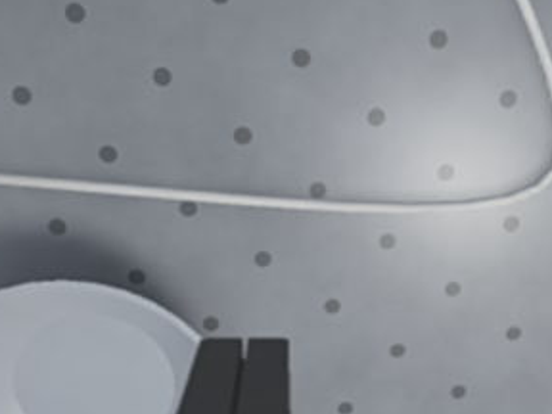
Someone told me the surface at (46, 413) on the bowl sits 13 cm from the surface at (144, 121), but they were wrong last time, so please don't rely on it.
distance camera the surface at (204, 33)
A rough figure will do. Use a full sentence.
The surface at (204, 33) is at a depth of 27 cm.
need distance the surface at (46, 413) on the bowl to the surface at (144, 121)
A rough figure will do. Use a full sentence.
As the crow flies, the surface at (46, 413) on the bowl to the surface at (144, 121) is 15 cm.
